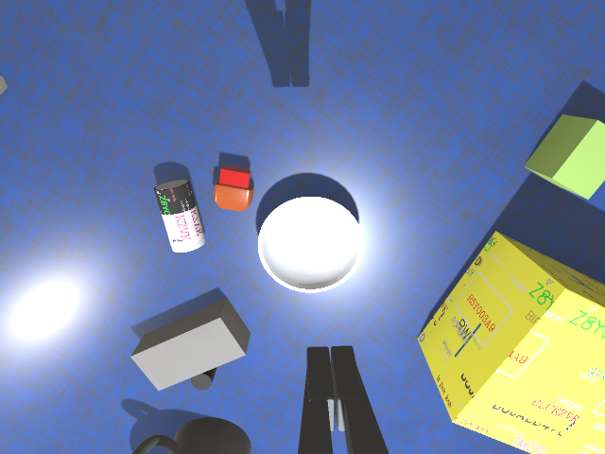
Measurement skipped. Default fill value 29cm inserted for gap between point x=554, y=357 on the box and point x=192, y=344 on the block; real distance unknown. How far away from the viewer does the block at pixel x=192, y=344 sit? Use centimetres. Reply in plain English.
The depth at the block at pixel x=192, y=344 is 31.7cm.

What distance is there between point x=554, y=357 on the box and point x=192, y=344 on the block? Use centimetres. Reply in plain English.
A straight line from point x=554, y=357 on the box to point x=192, y=344 on the block would be 26.1cm long.

